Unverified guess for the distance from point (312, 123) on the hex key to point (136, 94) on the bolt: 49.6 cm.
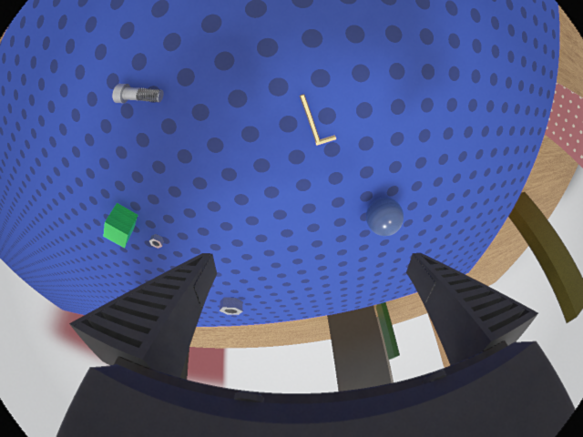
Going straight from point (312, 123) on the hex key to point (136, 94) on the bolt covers 13.6 cm.
